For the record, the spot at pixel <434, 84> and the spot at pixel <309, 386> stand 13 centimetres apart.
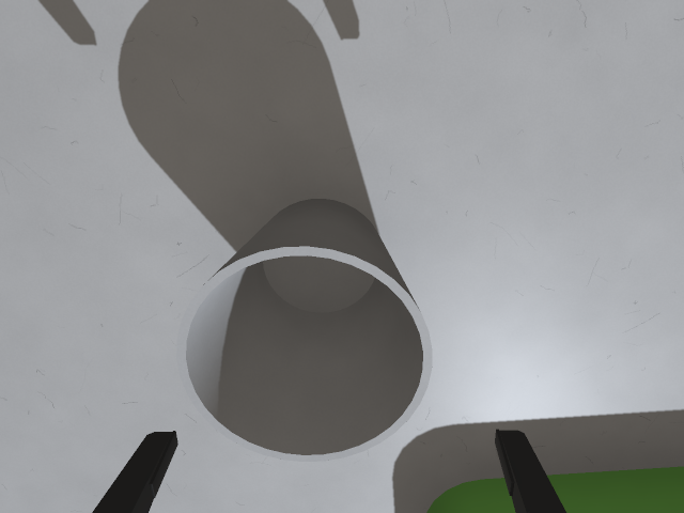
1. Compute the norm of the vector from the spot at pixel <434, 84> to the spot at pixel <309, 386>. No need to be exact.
13 centimetres
